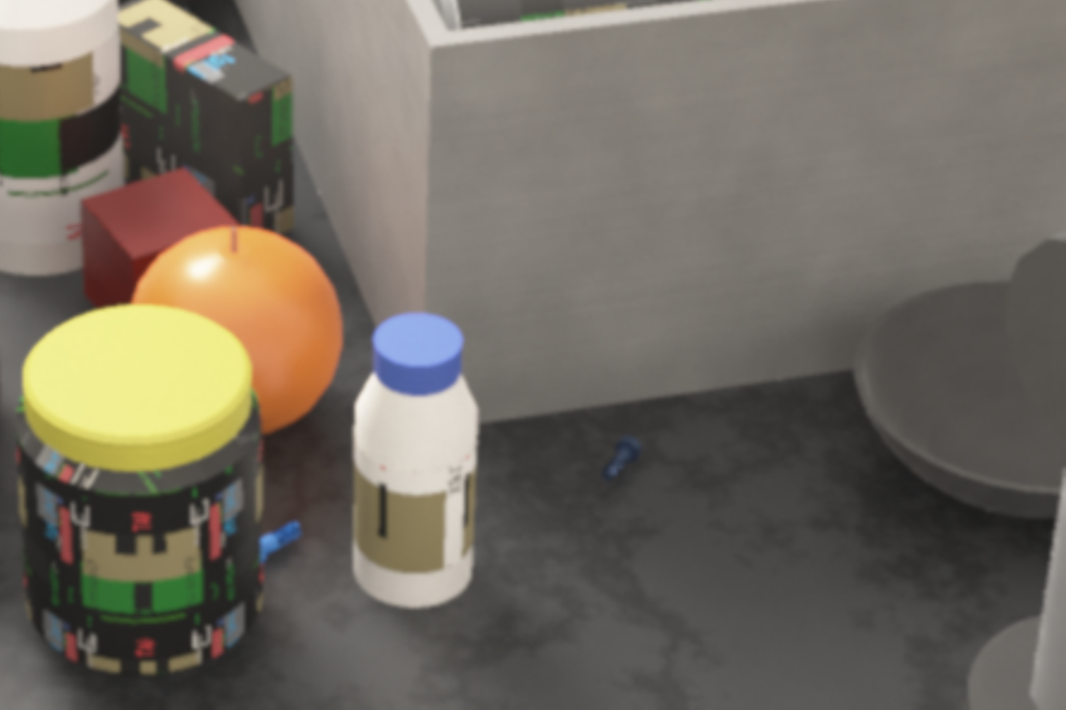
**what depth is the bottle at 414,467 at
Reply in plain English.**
The bottle at 414,467 has a depth from the camera of 45.3 in.

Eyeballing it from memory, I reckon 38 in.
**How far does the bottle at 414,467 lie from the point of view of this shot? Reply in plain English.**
Measured from the camera, the bottle at 414,467 is 45.3 in away.

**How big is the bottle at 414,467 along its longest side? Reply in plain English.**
The longest visible dimension of the bottle at 414,467 is 4.2 in.

